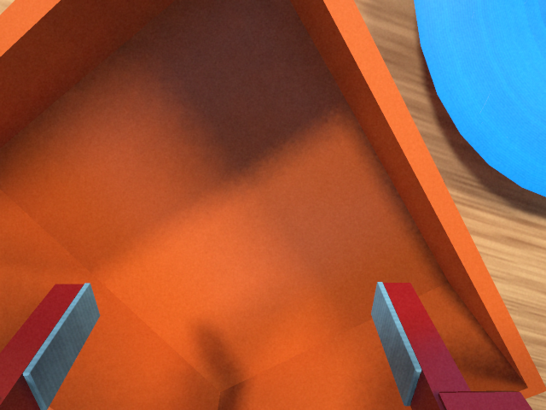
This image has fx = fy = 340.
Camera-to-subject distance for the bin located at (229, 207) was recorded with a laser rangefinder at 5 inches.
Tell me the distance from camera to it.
5 inches
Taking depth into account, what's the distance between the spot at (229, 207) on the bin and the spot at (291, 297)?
approximately 1.9 inches
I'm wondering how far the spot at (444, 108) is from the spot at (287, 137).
approximately 2.1 inches
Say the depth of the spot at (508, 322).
approximately 3.4 inches
